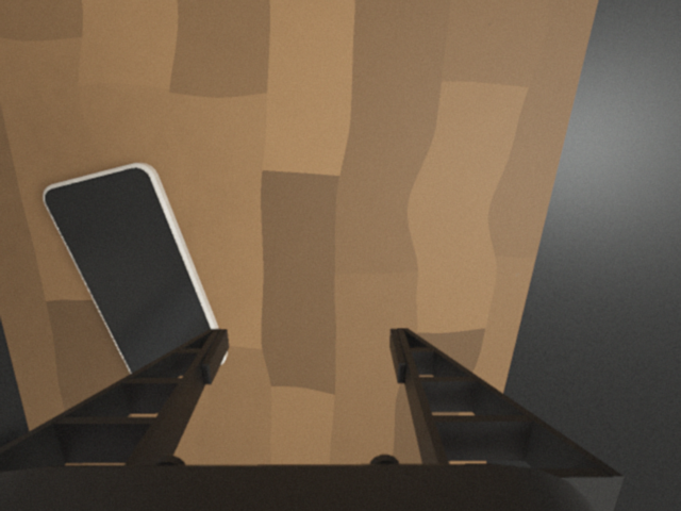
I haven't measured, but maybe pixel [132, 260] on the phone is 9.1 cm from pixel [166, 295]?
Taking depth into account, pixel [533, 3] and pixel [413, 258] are 15.4 cm apart.
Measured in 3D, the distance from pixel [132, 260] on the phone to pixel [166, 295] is 3 cm.
